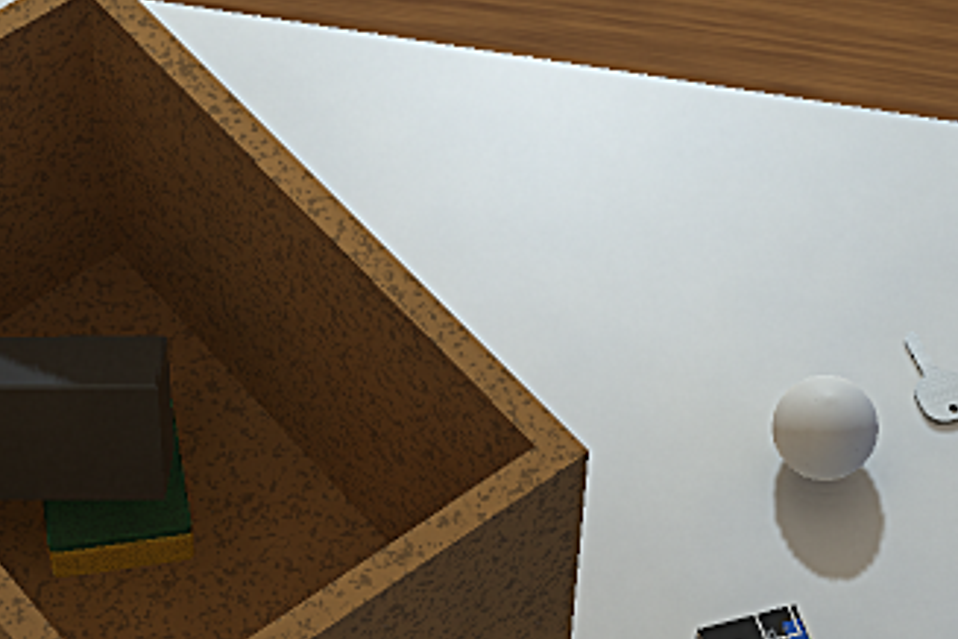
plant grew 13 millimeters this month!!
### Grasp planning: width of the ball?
~42 millimeters

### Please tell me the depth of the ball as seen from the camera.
~1205 millimeters

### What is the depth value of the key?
~1258 millimeters

